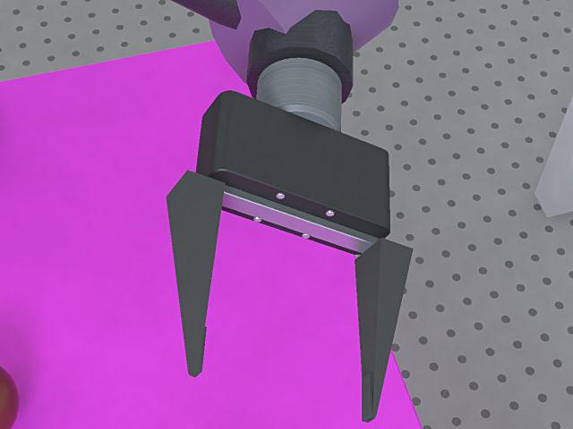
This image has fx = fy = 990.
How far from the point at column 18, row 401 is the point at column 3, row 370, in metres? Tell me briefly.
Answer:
My estimate is 0.026 metres.
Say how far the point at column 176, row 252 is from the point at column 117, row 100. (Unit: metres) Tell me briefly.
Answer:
Somewhere around 0.416 metres.
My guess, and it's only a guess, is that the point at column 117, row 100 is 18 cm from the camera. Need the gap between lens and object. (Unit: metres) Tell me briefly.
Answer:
That's 0.939 metres.
